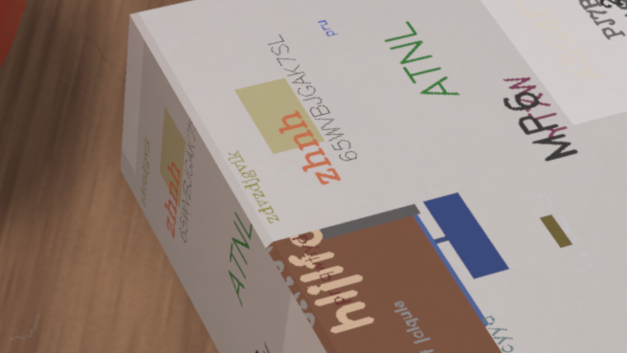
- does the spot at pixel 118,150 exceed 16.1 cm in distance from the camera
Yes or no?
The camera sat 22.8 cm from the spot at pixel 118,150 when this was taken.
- Yes.
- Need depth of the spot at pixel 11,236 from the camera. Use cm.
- Approximately 21.8 cm.
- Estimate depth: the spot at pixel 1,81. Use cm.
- Approximately 23.3 cm.
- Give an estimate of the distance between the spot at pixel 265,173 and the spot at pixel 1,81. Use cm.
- Approximately 4.7 cm.
